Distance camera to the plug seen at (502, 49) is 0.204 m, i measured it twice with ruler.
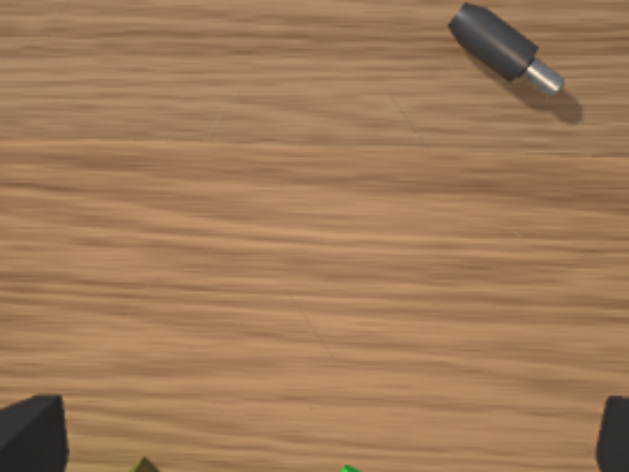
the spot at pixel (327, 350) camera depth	0.231 m
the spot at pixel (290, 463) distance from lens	0.236 m
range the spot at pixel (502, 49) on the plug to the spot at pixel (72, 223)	0.155 m
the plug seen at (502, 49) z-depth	0.204 m
